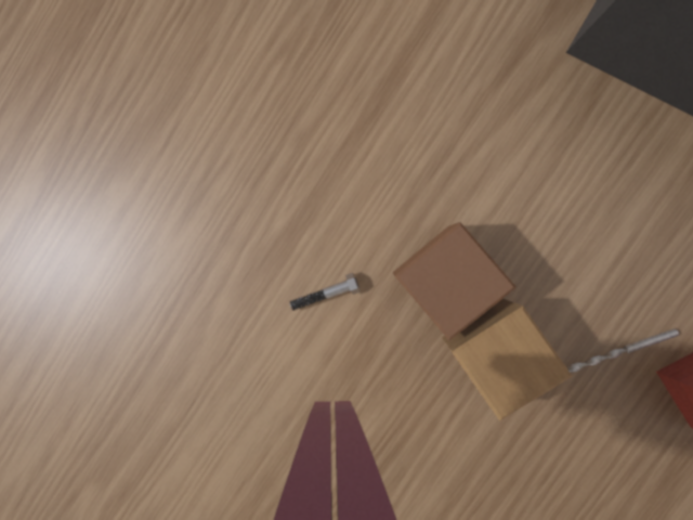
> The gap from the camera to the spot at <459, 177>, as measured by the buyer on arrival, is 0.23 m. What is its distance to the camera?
0.23 m.
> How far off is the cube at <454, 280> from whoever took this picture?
0.196 m.
